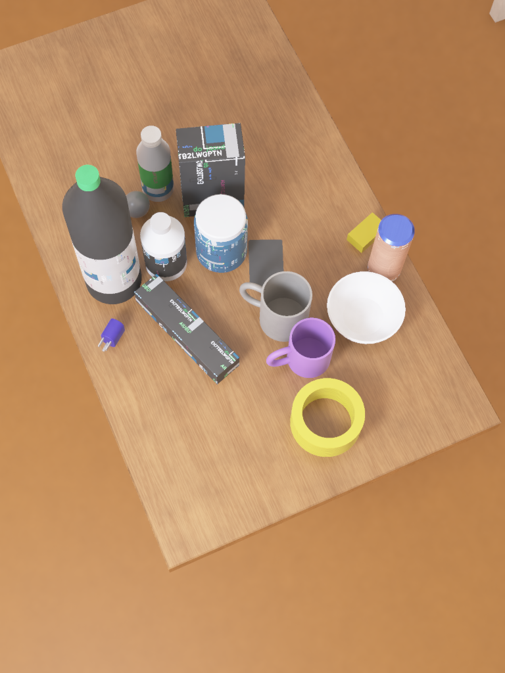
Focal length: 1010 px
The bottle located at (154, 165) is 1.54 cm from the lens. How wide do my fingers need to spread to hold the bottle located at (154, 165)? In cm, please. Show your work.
1.54 cm can't be right, so I'll go by the picture.
Depth ≈ 154.2 cm
Edge pixels: (139, 166), (171, 161)
Apparent size = √((171 − 139)² + (166 − 161)²) = 32 px
Actual size = depth × apparent size ÷ focal length = 154.2 × 32 ÷ 1010 = 4.9 cm
